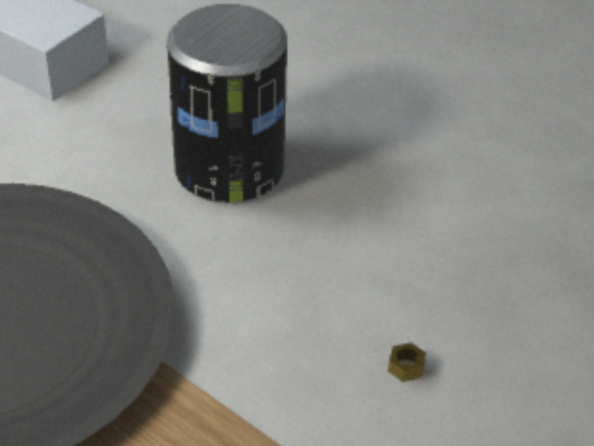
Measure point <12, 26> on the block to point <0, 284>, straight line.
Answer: 22.5 cm
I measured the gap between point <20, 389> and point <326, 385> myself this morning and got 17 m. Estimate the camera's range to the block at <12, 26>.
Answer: 85.4 cm
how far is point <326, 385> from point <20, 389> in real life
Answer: That 17 m doesn't fit this picture. I'd estimate 17.3 cm.
